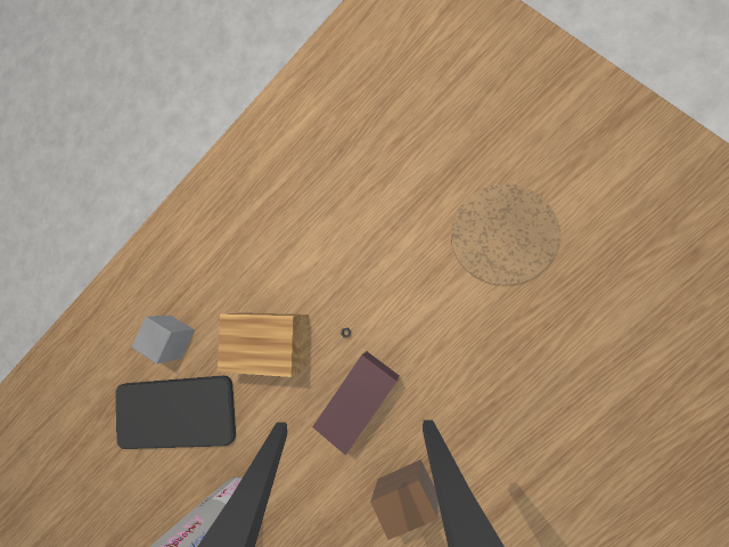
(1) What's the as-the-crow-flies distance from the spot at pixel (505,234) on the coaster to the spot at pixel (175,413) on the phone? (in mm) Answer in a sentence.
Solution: The distance is about 411 mm.
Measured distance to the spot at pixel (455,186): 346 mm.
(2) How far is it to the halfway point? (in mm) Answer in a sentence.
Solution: That comes to 173 mm.
